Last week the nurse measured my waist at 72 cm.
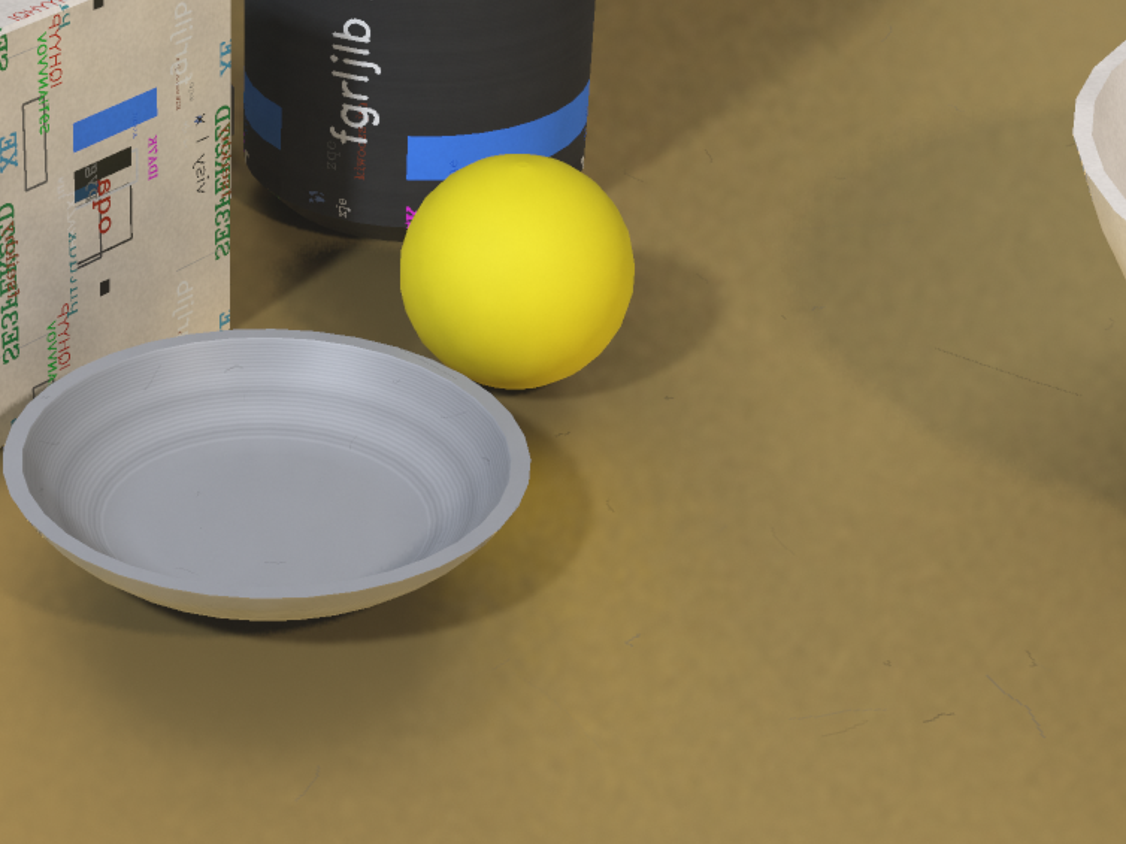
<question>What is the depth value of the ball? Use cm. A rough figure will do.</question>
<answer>51</answer>
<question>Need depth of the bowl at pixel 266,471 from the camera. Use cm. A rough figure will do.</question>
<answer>50</answer>
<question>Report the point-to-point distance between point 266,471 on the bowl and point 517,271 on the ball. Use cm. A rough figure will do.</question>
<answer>5</answer>
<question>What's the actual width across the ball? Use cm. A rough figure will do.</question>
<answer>4</answer>
